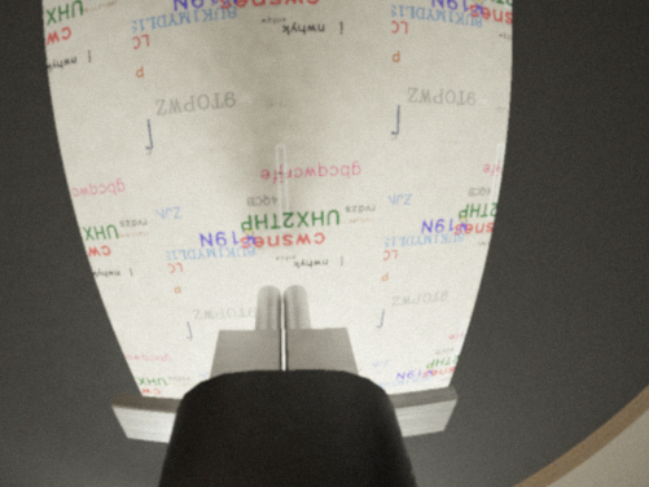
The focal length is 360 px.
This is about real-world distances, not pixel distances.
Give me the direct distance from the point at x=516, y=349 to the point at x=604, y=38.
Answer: Approximately 20.9 centimeters.
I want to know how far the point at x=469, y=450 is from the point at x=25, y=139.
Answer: The distance is about 41.6 centimeters.
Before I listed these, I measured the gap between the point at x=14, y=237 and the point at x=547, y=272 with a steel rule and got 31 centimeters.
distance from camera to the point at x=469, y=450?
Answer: 29.3 centimeters from the camera.
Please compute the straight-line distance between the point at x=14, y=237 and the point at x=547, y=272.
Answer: 31 centimeters
